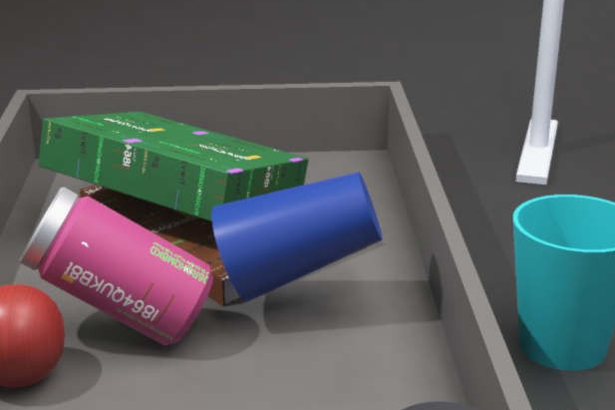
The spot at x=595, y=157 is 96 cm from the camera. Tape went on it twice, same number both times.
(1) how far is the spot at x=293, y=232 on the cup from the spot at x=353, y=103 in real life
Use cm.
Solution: around 31.6 cm
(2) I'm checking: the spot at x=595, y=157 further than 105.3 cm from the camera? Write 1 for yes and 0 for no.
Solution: 0
